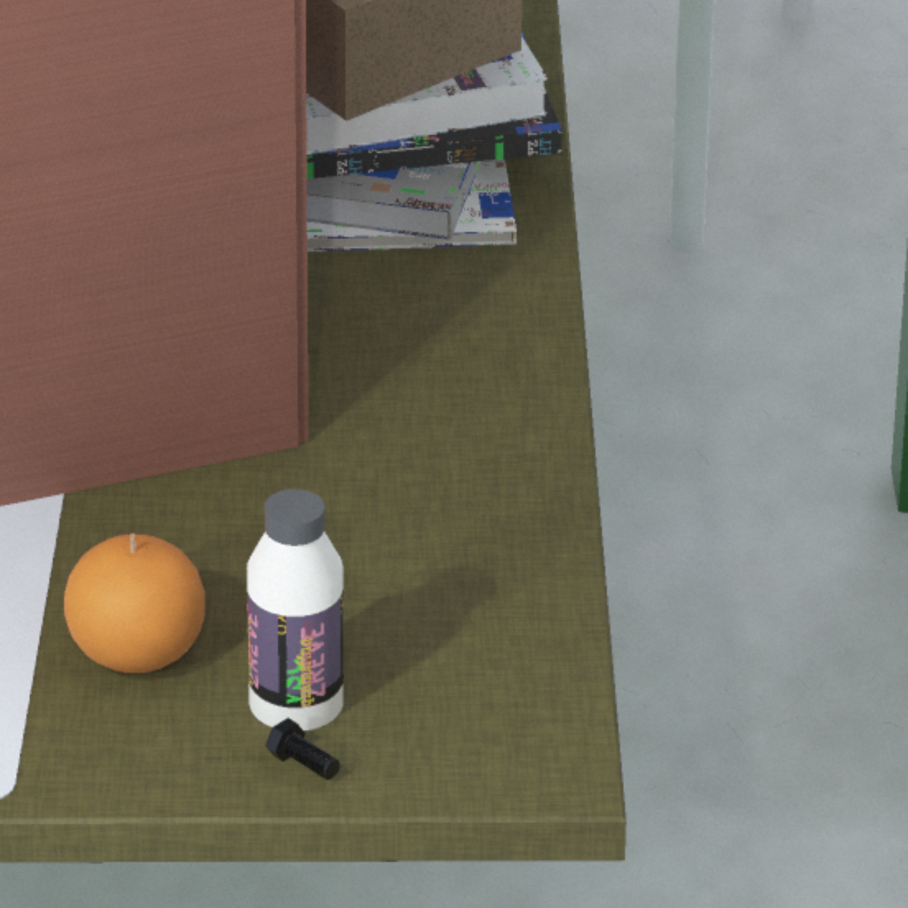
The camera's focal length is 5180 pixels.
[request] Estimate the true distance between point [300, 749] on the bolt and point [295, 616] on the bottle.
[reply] 0.07 meters
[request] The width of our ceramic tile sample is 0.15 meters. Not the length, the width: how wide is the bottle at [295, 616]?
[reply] 0.05 meters
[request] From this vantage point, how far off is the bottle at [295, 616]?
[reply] 2.59 meters
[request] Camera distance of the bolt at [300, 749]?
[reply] 2.6 meters
